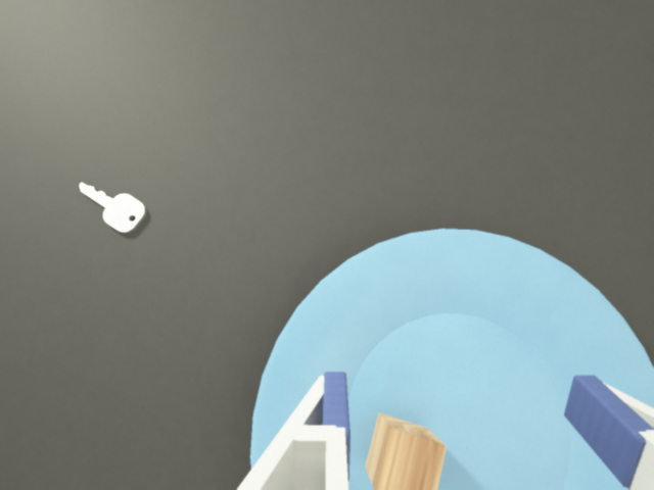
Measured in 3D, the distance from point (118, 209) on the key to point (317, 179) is 10.9 cm.
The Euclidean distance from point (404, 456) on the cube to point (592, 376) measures 9.3 cm.
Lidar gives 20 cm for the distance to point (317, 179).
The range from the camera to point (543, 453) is 17.2 cm.
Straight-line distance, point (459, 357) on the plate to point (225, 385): 12 cm.
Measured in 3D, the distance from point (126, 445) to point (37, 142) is 17 cm.
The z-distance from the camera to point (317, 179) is 20 cm.
